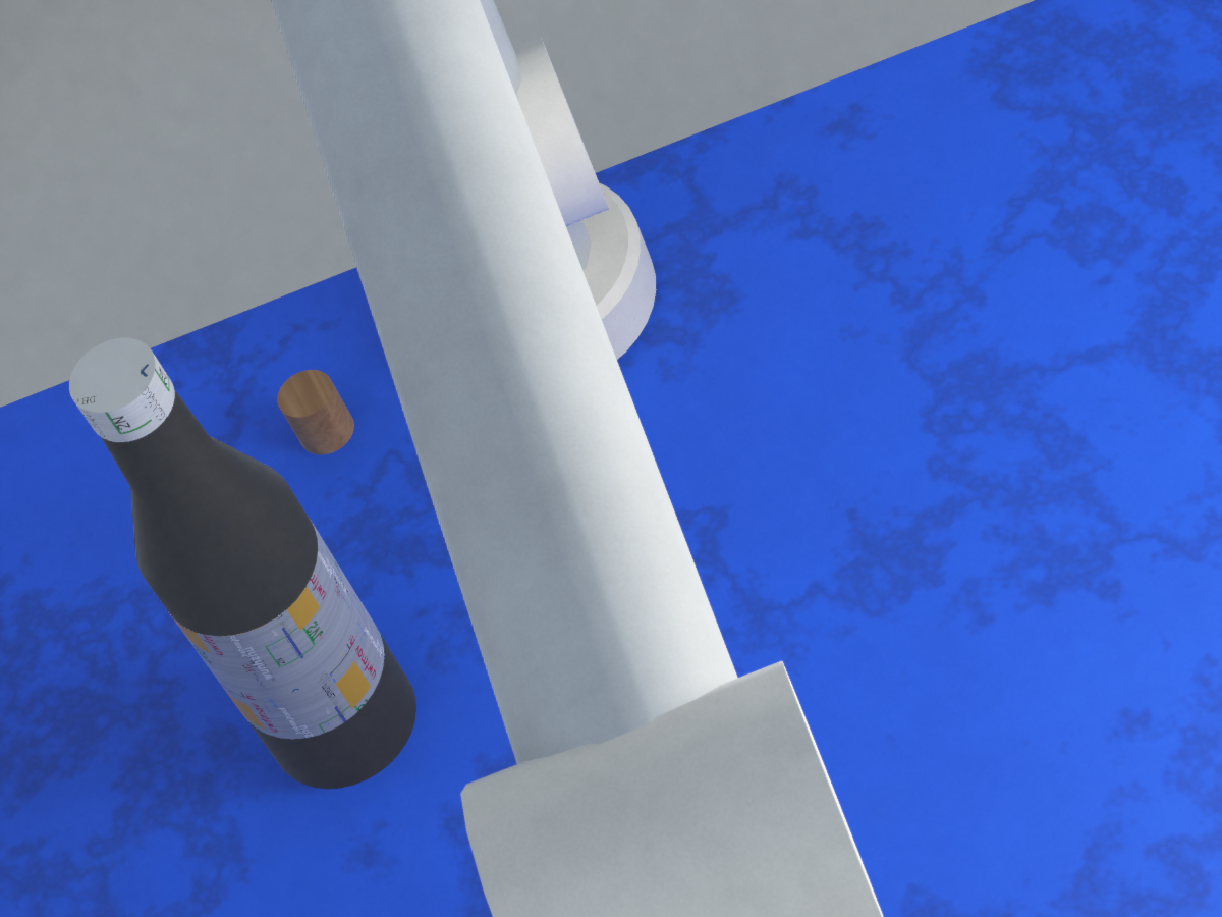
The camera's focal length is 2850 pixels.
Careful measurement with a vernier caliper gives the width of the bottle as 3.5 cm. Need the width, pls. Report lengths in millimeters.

35 mm.

